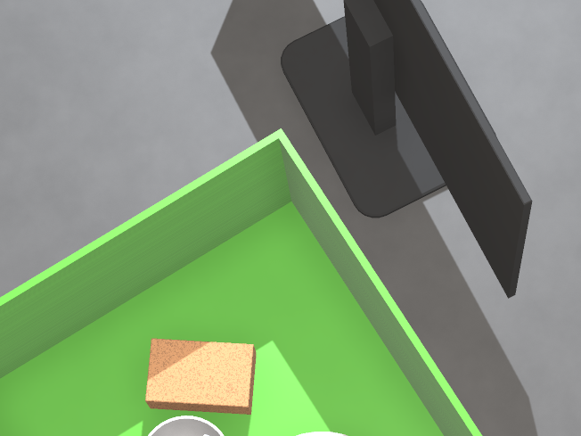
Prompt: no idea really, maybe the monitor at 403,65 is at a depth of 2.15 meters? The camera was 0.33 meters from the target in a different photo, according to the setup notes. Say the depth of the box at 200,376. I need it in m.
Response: 2.18 meters

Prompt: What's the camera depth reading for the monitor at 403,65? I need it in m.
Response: 2.06 meters

